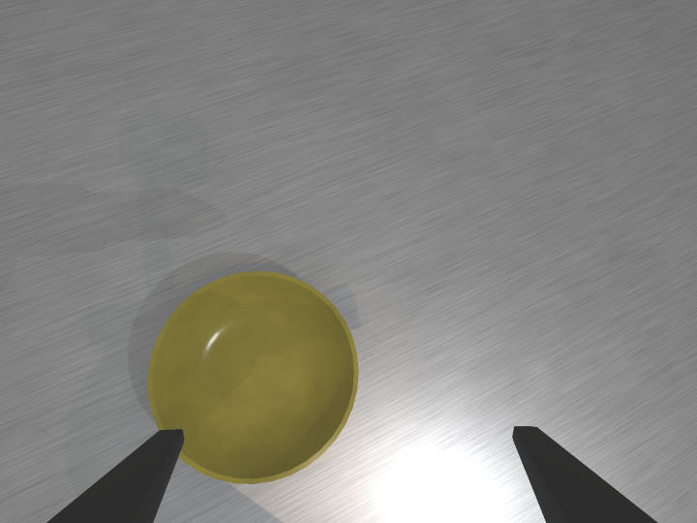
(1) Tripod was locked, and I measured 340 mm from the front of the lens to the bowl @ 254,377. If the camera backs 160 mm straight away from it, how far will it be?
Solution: 500 mm
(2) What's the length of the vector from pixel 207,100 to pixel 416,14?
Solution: approx. 221 mm
